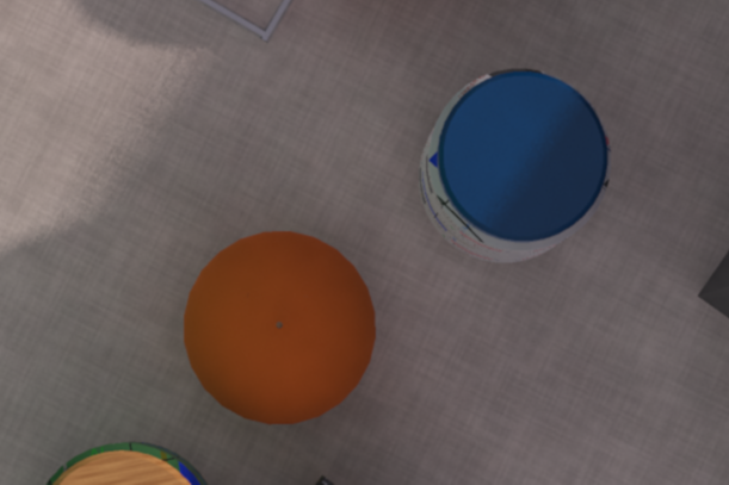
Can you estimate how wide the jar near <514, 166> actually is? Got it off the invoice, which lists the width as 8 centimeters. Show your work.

True size = 8.0 cm (from the question)
There's nothing to calculate: the width is 8.0 cm.
